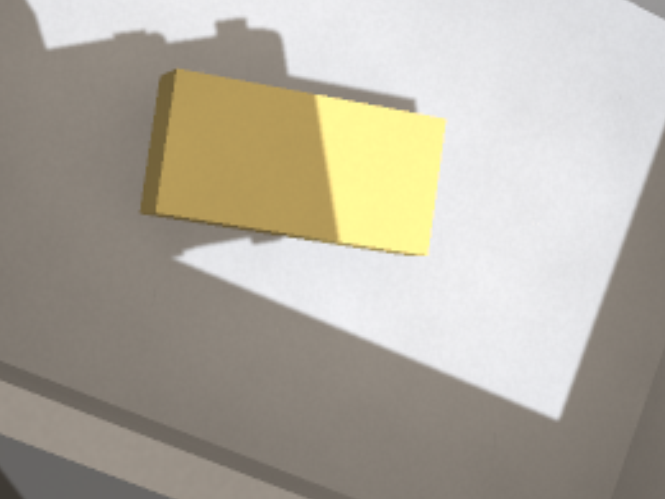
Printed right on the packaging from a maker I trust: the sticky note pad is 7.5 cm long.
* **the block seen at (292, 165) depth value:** 22 cm
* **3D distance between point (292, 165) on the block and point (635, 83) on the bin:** 6 cm
